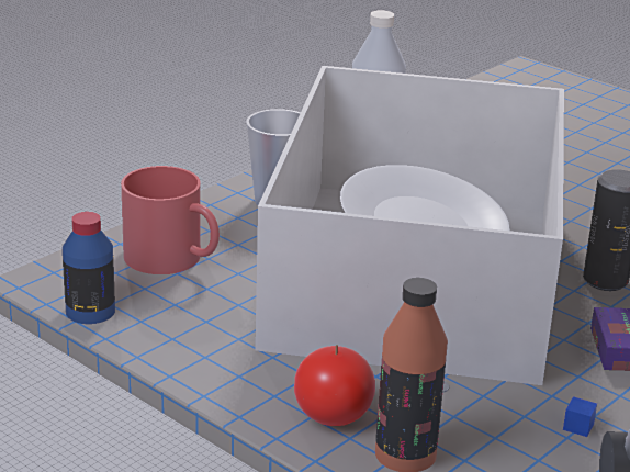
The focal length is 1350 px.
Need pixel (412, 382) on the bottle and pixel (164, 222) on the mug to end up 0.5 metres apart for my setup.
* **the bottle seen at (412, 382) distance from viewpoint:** 1.2 metres.
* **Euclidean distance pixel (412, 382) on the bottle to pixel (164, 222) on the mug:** 0.4 metres.
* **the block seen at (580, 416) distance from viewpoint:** 1.3 metres.
